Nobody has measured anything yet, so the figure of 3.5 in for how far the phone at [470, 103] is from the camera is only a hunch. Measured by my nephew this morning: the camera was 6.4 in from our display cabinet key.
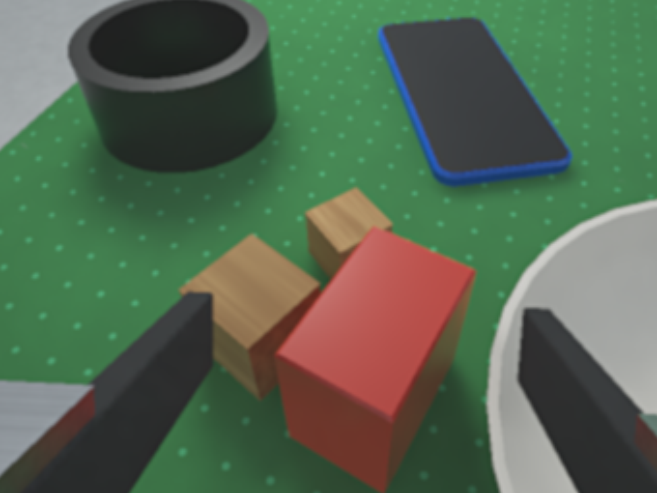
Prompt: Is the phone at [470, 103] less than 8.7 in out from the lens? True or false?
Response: false

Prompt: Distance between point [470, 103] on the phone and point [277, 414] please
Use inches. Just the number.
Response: 7.5

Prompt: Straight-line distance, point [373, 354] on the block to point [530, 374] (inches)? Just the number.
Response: 1.6

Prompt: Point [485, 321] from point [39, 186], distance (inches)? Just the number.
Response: 8.4

